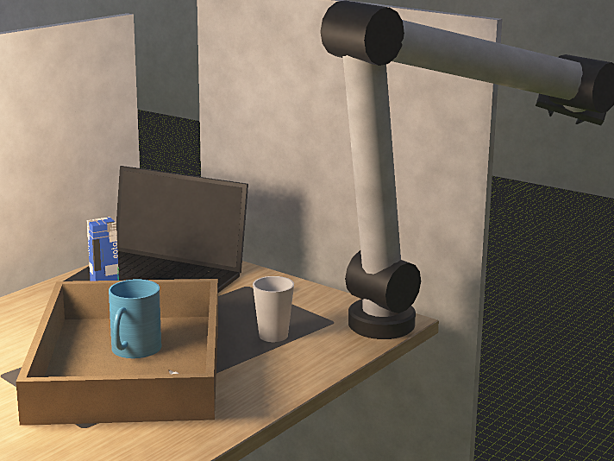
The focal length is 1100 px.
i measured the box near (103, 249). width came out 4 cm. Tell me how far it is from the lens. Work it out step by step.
True span ~ 4.0 cm (given)
Edges: (89, 249), (116, 248)
Apparent span = sqrt((116 - 89)**2 + (249 - 248)**2) = 27 px
Distance from the camera = focal length * true span / apparent span = 1100 * 4.0 / 27 = 163.0 cm
